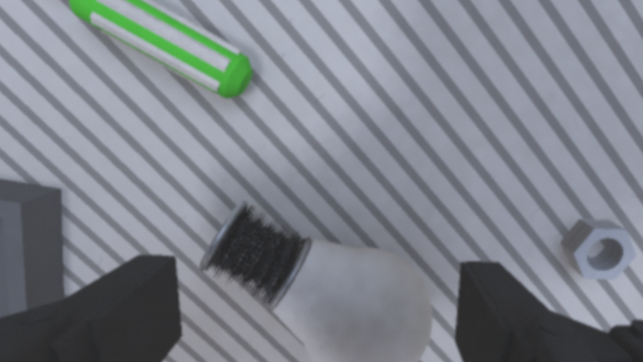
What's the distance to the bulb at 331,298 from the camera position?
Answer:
11.1 cm
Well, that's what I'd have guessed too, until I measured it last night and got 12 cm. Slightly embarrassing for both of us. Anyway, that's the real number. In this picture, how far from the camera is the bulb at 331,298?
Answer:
12 cm
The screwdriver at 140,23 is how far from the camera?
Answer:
12.7 cm
